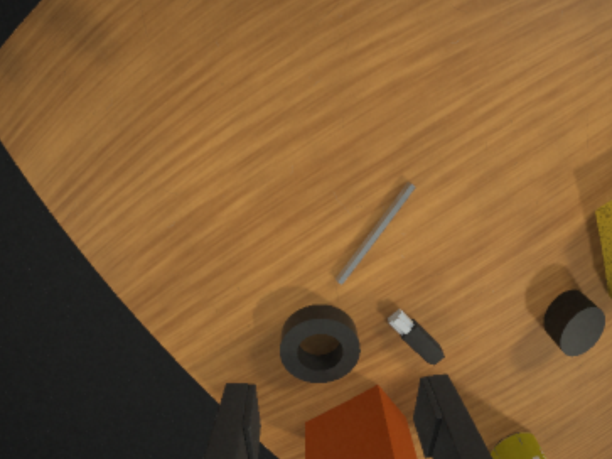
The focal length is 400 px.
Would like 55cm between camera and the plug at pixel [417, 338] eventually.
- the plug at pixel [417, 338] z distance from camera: 27cm.
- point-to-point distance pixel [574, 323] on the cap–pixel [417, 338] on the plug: 13cm.
